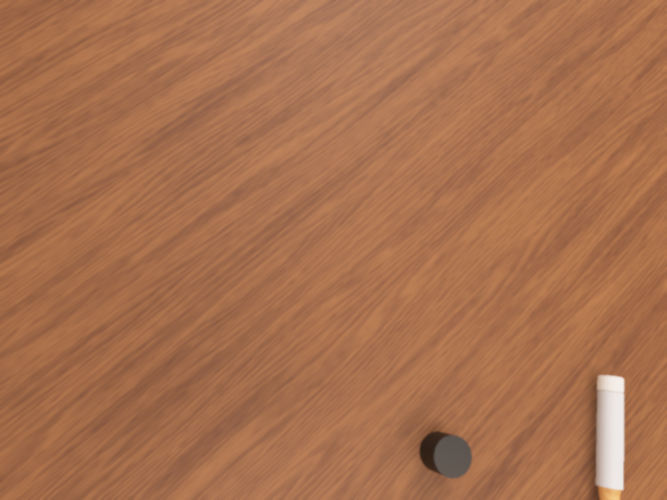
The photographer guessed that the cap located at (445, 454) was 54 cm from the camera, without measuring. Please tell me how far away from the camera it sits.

33.3 cm

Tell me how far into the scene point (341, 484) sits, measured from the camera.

33.9 cm

